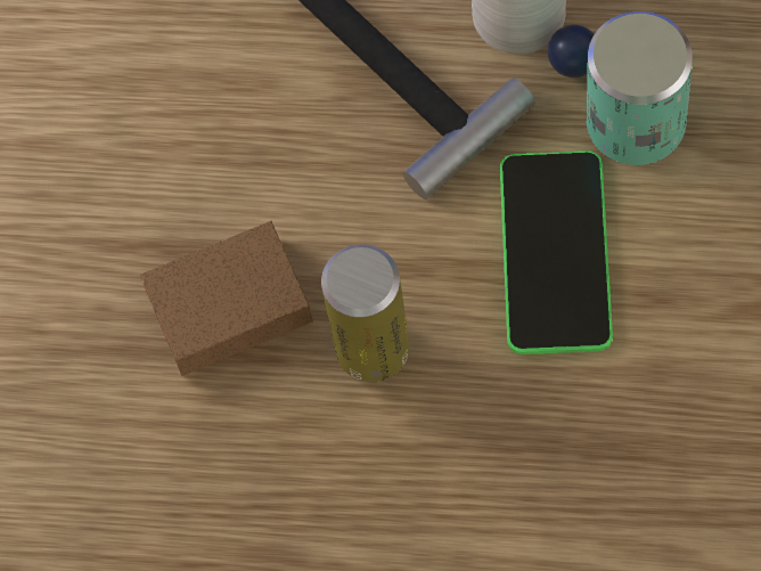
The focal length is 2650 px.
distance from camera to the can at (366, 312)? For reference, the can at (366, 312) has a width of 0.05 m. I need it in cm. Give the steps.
Real span = 5.0 cm (from the question)
Endpoints: (329, 319), (403, 307)
Apparent span = sqrt((403 - 329)**2 + (319 - 307)**2) = 75 px
Distance from the camera = focal length * real span / apparent span = 2650 * 5.0 / 75 = 176.7 cm
